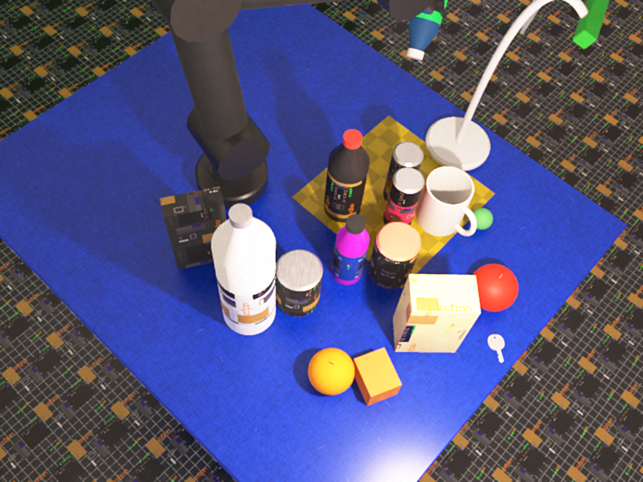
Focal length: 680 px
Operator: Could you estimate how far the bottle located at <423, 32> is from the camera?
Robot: It's 120 centimetres away.
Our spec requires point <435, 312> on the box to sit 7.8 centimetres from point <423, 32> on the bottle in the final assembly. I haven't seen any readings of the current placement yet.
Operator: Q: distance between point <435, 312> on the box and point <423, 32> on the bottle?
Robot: It's about 52.2 centimetres.
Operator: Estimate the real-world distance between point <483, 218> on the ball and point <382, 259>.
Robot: Somewhere around 23.4 centimetres.
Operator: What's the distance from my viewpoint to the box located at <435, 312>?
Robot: Somewhere near 98.2 centimetres.
